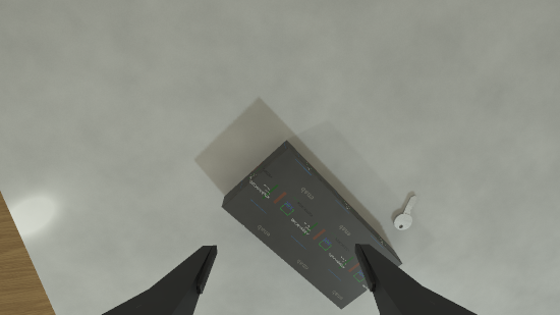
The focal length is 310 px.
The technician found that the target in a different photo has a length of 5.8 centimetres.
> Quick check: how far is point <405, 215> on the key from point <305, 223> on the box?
about 10.5 centimetres
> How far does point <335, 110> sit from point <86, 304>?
about 31.8 centimetres
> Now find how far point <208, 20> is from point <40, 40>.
about 12.8 centimetres
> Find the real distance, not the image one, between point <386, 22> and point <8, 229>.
about 140.4 centimetres
